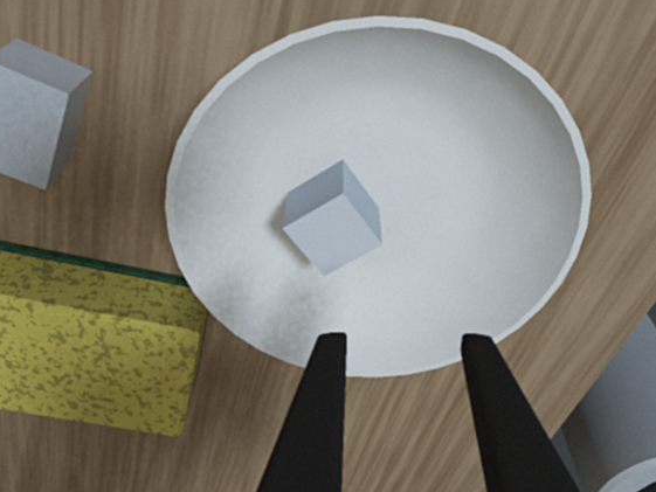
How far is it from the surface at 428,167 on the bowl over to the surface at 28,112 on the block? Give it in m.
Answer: Approximately 0.15 m.
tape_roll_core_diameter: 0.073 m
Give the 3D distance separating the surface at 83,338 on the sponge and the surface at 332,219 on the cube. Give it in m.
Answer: It comes to 0.12 m.
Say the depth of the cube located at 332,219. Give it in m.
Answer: Approximately 0.224 m.
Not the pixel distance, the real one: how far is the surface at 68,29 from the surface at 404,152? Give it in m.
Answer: About 0.133 m, straight-line.
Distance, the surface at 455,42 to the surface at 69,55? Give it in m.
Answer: 0.141 m or so.
